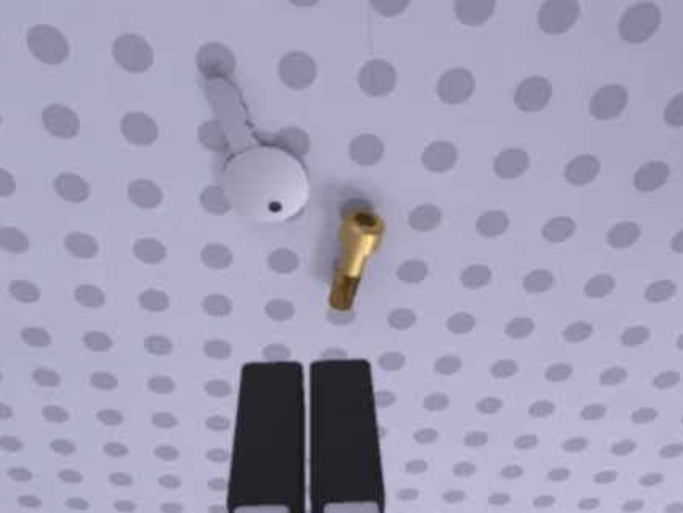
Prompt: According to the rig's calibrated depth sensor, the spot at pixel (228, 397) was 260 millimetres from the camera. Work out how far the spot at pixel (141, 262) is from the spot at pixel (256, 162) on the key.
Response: around 61 millimetres

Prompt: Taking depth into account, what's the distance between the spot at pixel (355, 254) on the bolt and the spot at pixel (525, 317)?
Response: around 78 millimetres

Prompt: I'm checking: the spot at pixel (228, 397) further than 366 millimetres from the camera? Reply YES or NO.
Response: NO

